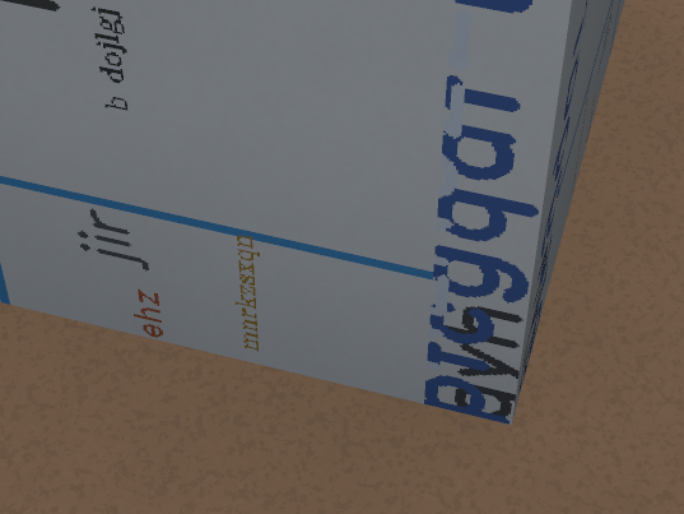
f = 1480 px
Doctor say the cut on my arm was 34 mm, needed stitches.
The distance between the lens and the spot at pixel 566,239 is 184 mm.
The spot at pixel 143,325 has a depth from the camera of 170 mm.
